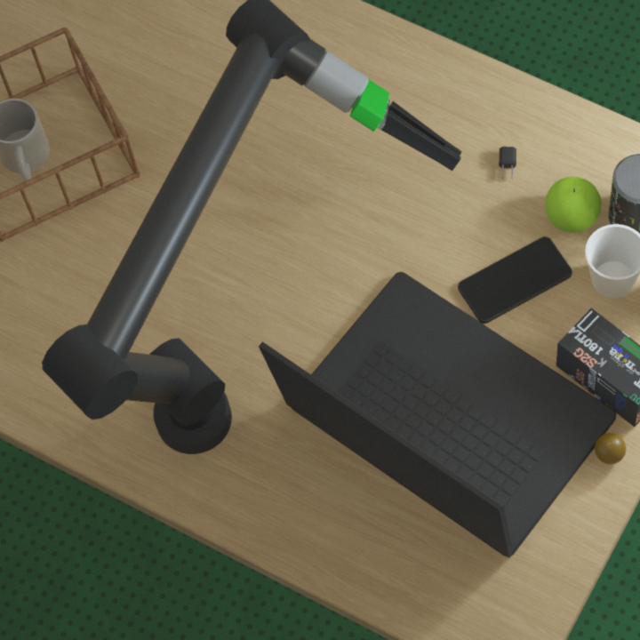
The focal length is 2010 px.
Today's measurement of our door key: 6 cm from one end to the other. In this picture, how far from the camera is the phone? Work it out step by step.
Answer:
True size ≈ 14.3 cm
Edges: (468, 305), (561, 254)
Apparent size = sqrt((561 - 468)^2 + (305 - 254)^2) = 106 px
Distance from the camera = focal length * true size / apparent size = 2010 * 14.3 / 106 = 271.2 cm
